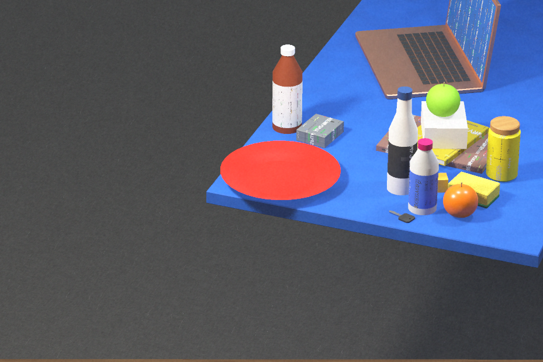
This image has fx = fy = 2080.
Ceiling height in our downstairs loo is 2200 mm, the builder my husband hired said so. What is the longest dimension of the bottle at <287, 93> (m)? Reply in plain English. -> The true length of the bottle at <287, 93>, not its pixel size, is 0.2 meters.
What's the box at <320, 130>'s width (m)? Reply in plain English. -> For the box at <320, 130>, the width is 0.08 meters.
